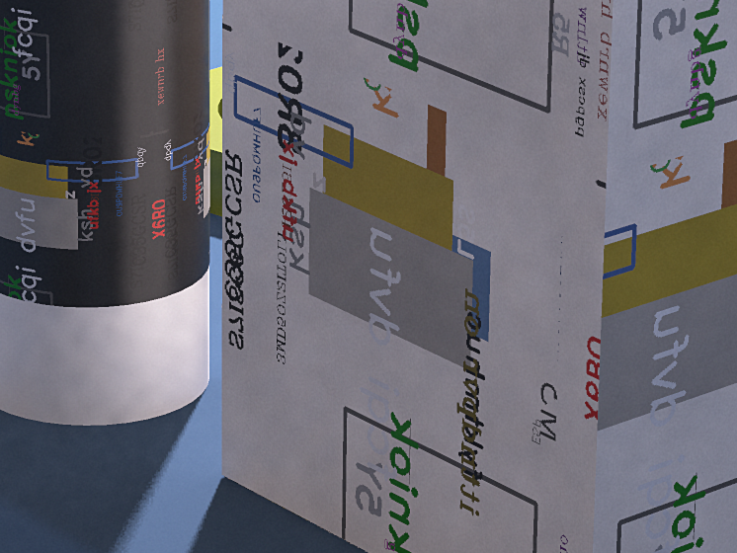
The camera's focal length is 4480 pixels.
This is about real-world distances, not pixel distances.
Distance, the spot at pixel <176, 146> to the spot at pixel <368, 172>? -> 12 cm
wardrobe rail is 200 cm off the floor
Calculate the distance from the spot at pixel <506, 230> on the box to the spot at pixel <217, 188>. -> 35 cm
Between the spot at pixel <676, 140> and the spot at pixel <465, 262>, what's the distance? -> 8 cm
